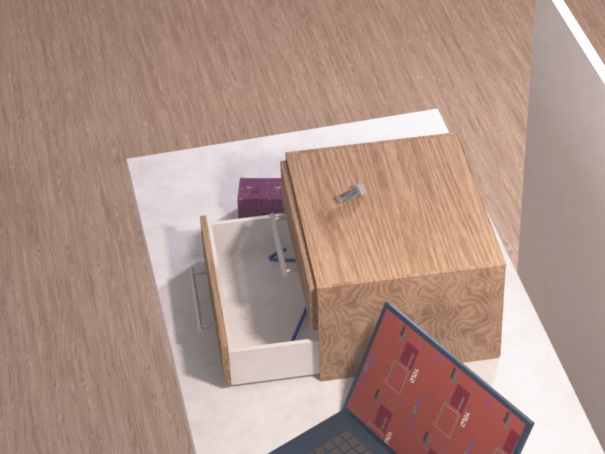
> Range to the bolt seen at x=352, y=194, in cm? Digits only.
299
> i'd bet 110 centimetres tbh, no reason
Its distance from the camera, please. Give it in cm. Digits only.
299
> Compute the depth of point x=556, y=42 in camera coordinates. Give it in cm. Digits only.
337
